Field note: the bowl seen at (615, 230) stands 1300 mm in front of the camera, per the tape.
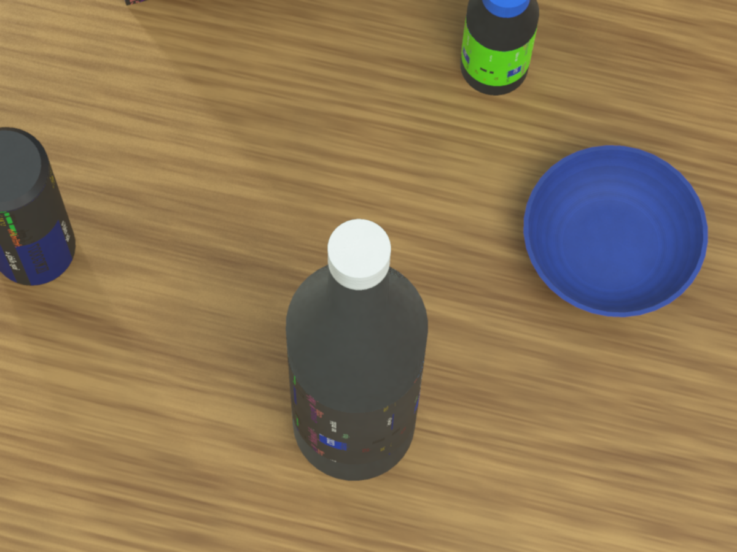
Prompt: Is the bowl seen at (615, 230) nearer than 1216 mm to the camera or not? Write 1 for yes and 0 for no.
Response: 0

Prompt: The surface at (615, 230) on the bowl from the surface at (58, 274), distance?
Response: 362 mm

